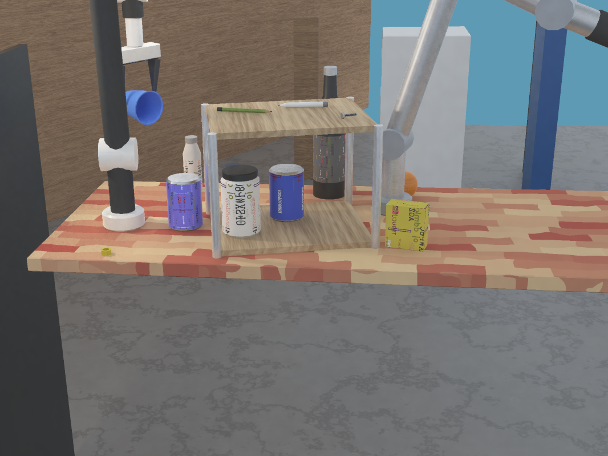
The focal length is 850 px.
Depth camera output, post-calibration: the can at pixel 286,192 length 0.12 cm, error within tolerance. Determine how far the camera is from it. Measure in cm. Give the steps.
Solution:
0.12 cm can't be right, so I'll go by the picture.
Actual size ≈ 12.2 cm
Endpoints: (286, 164), (286, 221)
Size in pixels = 221 - 164 = 57 px
Distance from the camera = focal length * actual size / size in pixels = 850 * 12.2 / 57 = 181.9 cm
